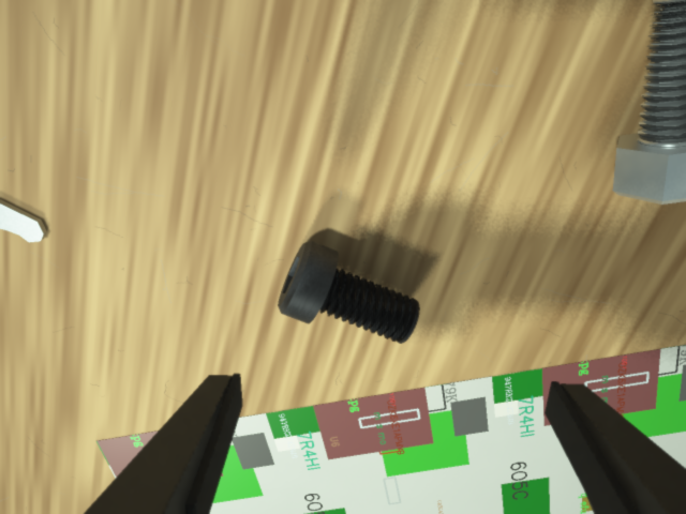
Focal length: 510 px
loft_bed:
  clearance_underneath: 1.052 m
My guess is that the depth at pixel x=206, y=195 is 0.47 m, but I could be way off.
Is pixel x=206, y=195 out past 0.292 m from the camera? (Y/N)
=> N
